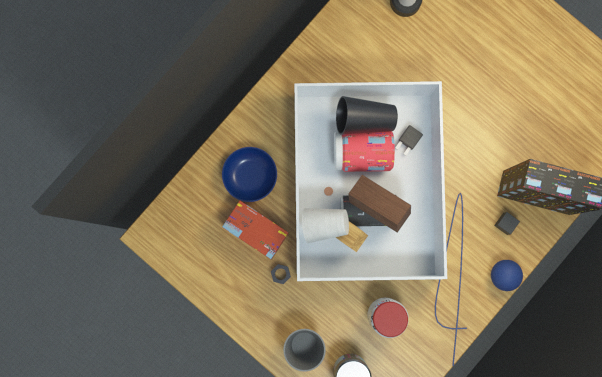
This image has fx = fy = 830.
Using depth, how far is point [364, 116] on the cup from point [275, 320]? 0.47 meters
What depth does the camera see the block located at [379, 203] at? 1.66 meters
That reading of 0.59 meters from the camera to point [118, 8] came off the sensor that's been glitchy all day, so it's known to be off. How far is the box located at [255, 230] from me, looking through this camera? 1.71 meters
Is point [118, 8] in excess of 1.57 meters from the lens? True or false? true
